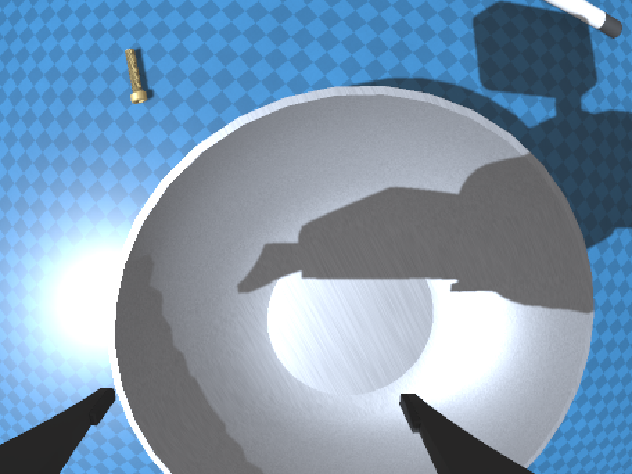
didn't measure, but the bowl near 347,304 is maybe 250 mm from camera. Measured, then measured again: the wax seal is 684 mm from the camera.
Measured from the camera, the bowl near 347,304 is 200 mm away.
